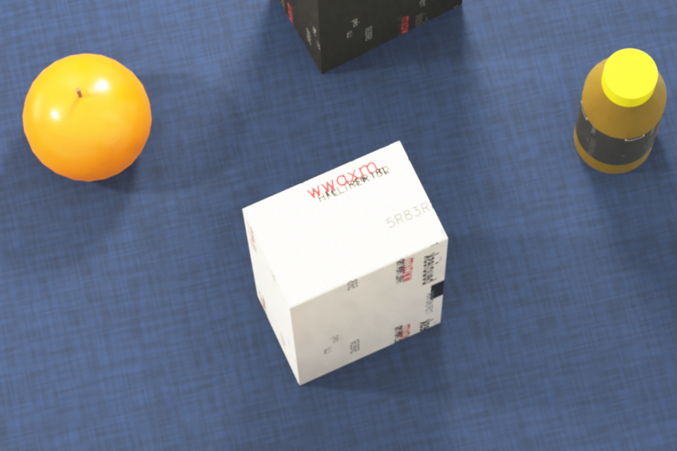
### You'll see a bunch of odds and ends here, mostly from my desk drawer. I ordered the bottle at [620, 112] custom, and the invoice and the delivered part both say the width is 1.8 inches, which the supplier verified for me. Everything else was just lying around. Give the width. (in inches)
1.8 inches

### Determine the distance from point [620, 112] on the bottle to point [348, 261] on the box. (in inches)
7.9 inches

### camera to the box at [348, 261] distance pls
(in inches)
45.7 inches

